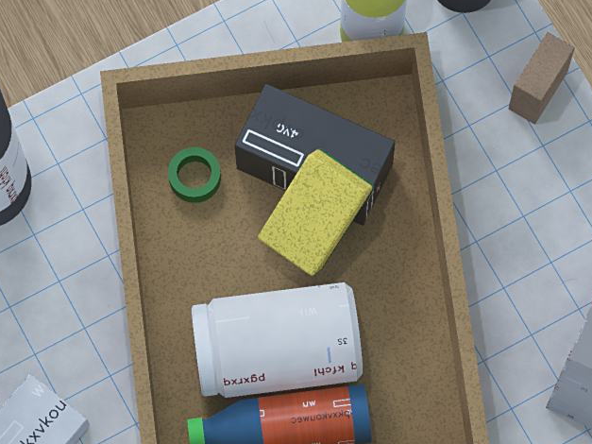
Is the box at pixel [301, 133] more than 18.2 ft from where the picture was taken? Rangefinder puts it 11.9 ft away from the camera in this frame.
no

